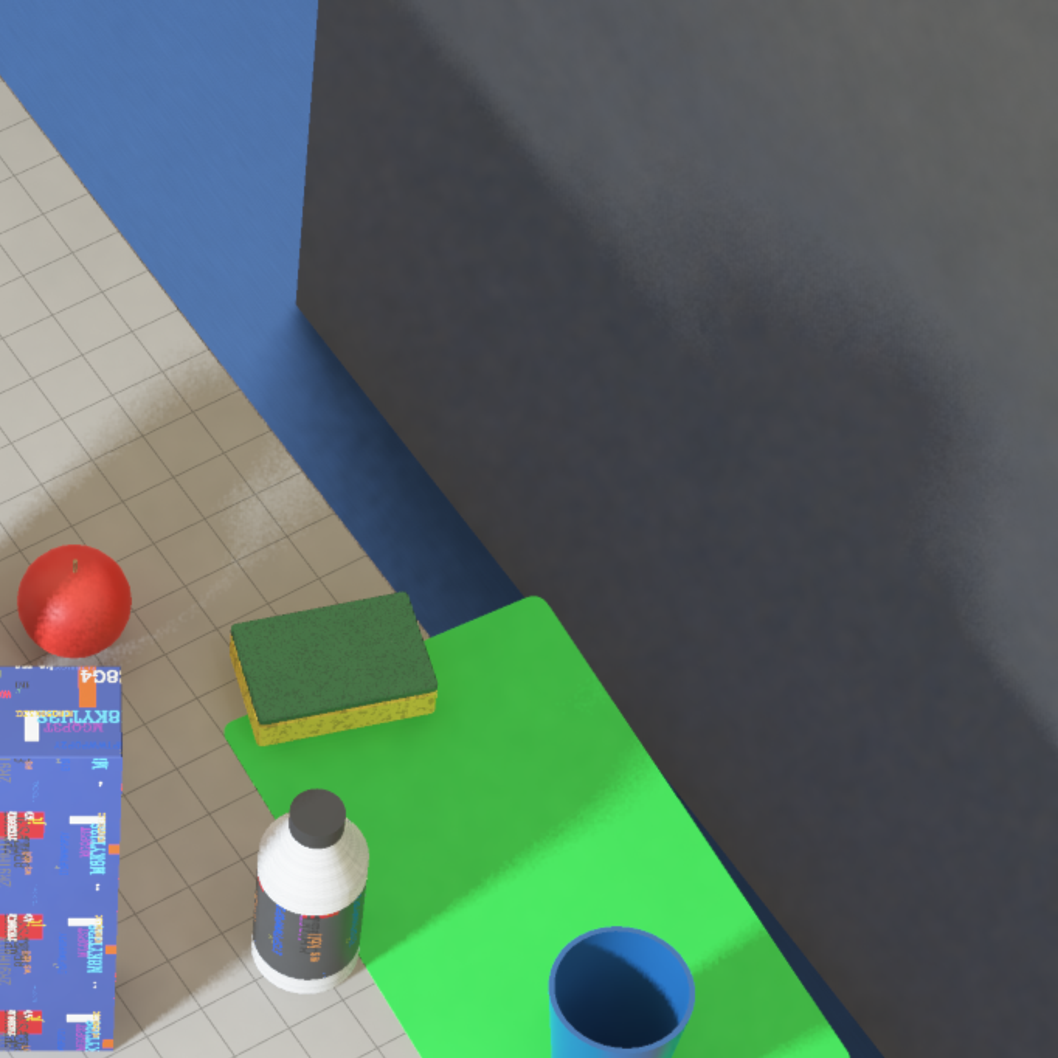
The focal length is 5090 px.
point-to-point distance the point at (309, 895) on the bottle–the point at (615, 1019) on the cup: 0.2 meters
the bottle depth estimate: 2.7 meters
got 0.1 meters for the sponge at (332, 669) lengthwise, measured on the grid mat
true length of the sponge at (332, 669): 0.1 meters
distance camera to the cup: 2.5 meters
